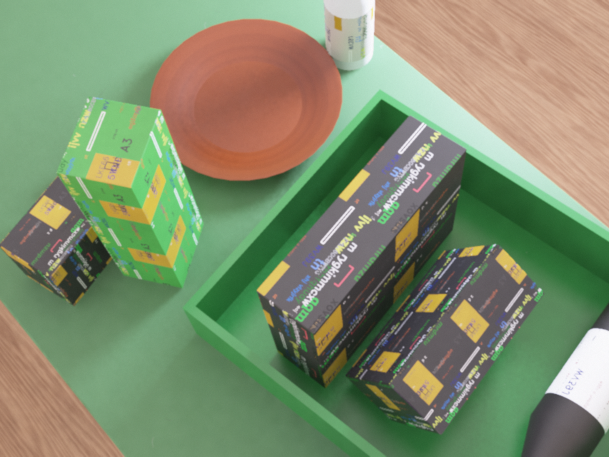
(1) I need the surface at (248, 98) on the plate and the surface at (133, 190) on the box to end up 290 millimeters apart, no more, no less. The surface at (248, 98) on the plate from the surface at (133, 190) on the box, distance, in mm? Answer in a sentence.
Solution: The straight-line distance between the surface at (248, 98) on the plate and the surface at (133, 190) on the box is 313 millimeters.
